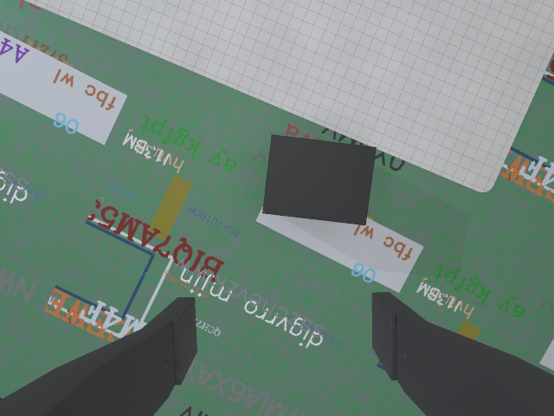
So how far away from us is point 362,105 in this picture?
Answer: ~0.251 m.
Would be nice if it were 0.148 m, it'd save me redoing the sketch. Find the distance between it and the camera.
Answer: ~0.251 m.
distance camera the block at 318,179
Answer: ~0.201 m.
